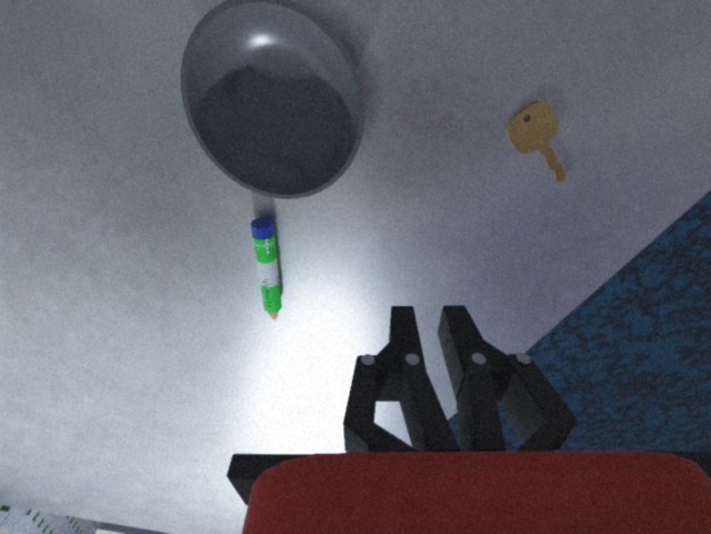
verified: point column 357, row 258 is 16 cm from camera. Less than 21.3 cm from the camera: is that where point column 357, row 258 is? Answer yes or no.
yes
